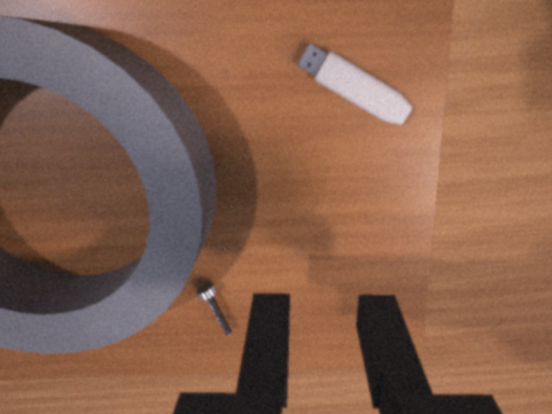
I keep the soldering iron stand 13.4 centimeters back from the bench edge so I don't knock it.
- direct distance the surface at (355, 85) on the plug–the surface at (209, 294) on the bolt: 9.3 centimeters
